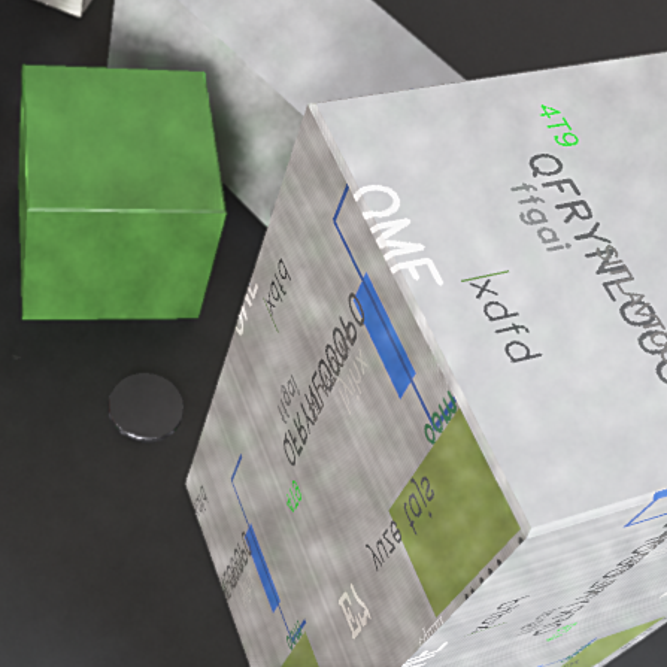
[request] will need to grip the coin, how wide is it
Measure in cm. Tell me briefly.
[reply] For the coin, the width is 1.8 centimetres.
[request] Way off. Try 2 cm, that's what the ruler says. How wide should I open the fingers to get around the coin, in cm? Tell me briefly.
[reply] The physical width of the coin comes out to 2 centimetres.
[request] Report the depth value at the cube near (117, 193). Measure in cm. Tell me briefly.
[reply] The cube near (117, 193) sits 28.5 centimetres from the camera.
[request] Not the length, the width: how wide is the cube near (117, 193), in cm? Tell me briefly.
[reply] For the cube near (117, 193), the width is 5 centimetres.
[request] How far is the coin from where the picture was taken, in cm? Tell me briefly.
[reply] The camera is separated from the coin by 30.6 centimetres.
